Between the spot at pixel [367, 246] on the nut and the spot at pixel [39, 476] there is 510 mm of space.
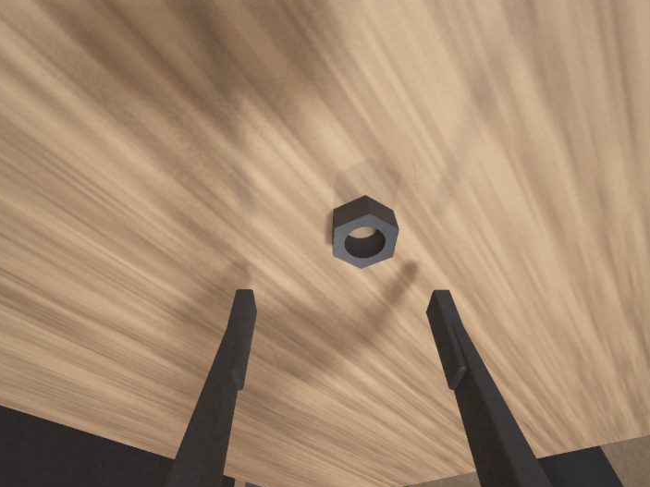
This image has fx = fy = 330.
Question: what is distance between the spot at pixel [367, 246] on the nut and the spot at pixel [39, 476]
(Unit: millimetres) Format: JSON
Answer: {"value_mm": 510}

